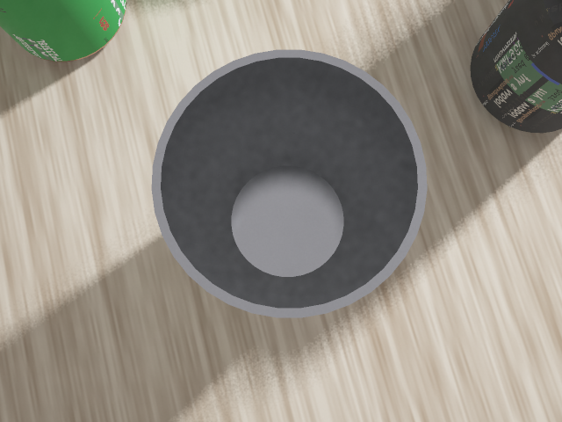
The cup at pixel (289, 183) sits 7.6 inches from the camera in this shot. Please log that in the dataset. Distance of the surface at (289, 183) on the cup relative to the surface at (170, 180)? around 2.8 inches
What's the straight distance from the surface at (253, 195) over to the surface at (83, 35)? around 3.5 inches
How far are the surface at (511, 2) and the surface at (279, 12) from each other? around 3.5 inches
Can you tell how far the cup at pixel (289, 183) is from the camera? 7.6 inches
